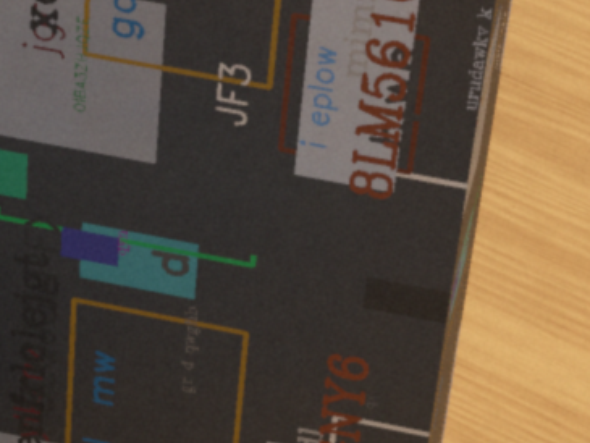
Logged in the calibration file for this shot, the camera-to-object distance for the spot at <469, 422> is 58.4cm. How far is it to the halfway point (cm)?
29.2
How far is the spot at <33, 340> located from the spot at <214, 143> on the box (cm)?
5.9
